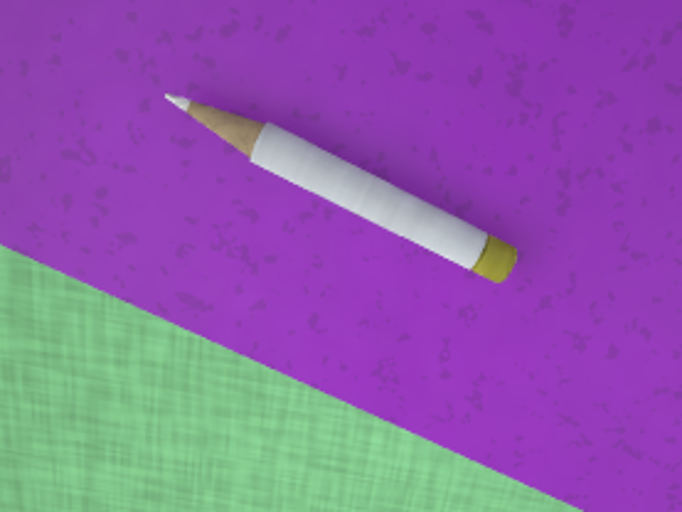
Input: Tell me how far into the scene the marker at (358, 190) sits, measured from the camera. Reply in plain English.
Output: Depth: 0.196 m.
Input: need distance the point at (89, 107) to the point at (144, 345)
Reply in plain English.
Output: Estimated: 0.073 m.
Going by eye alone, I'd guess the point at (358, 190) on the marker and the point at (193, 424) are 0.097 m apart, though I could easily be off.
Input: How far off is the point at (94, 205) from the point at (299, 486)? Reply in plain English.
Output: Looks like 0.112 m.
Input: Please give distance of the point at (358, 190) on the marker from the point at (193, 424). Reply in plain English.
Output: Close to 0.104 m.
